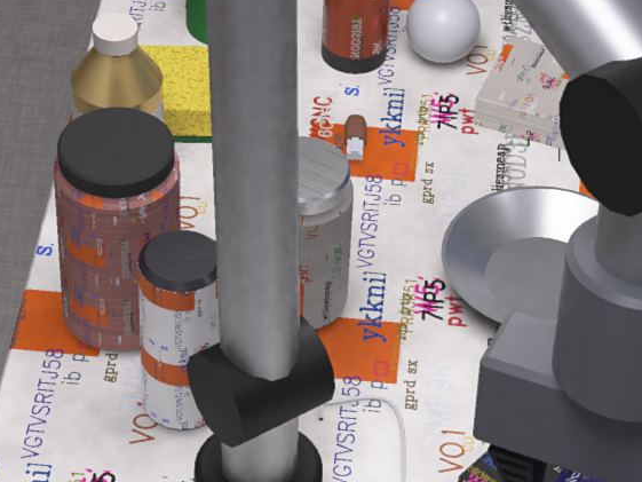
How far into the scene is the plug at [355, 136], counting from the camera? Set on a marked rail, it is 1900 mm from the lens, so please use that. 1900 mm
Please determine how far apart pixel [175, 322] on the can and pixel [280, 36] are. approx. 329 mm
